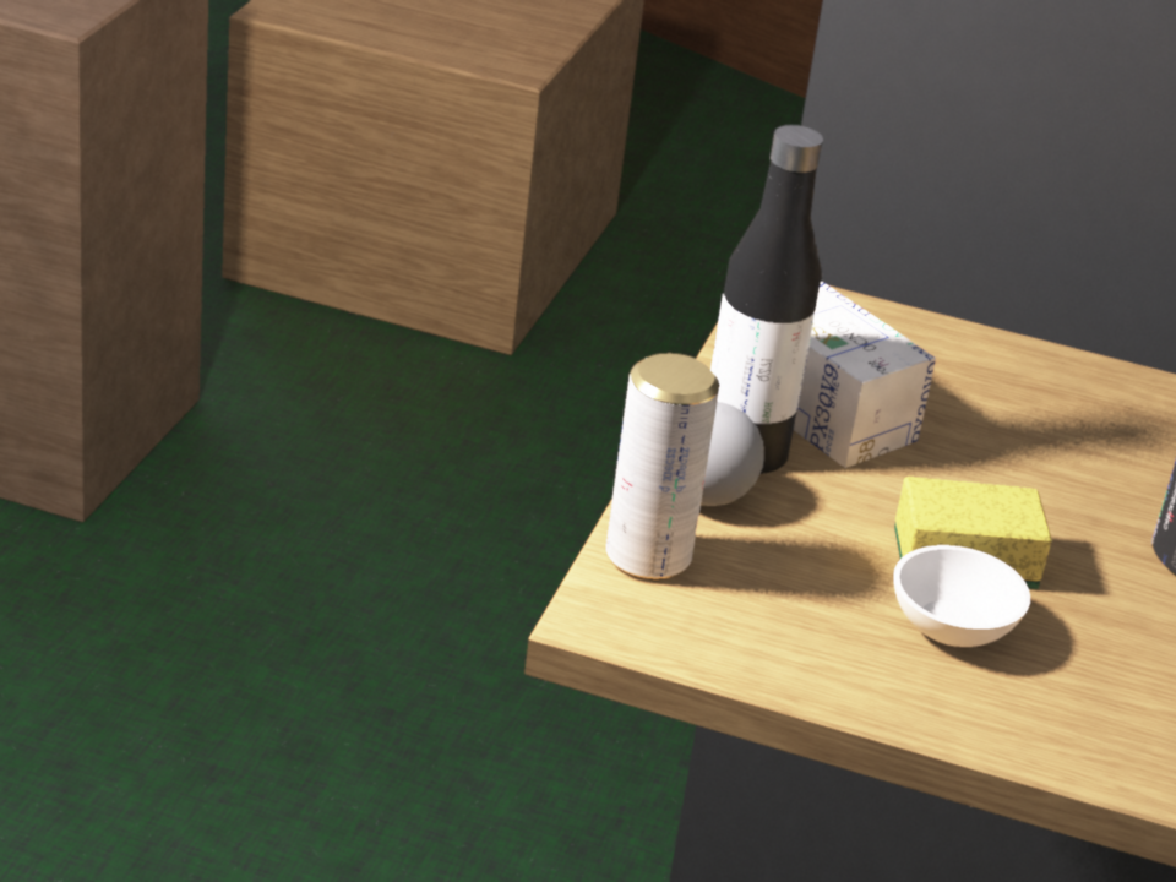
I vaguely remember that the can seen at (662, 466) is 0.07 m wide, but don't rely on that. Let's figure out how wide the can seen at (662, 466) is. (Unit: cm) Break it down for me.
Depth ≈ 138.6 cm
Endpoints: (619, 459), (704, 473)
Apparent span = √((704 − 619)² + (473 − 459)²) = 86 px
Focal length ≈ 2340 px
Real span = depth × apparent span / focal length = 138.6 × 86 / 2340 = 5.1 cm
